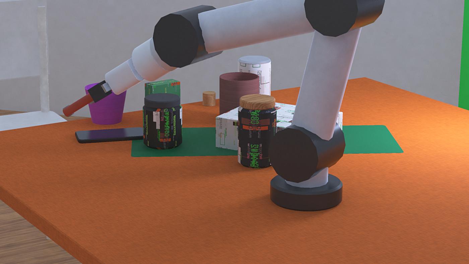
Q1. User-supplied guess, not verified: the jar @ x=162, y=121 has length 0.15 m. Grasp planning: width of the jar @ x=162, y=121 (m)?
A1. 0.08 m

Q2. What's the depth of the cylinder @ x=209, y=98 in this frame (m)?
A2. 2.66 m

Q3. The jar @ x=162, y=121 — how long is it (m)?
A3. 0.11 m

